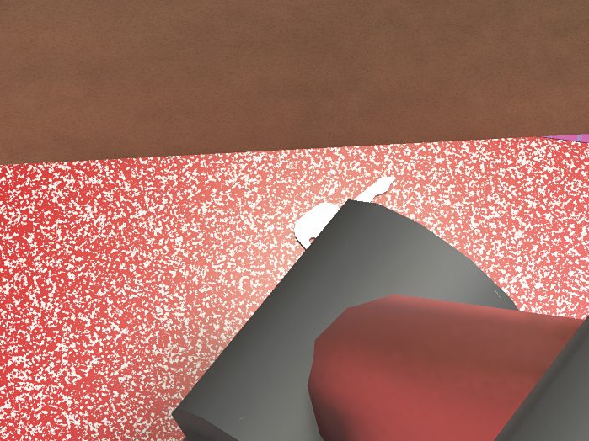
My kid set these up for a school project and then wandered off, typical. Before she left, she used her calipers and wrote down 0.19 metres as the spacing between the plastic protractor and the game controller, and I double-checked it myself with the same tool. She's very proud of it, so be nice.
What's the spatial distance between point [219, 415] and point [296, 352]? About 0.034 metres
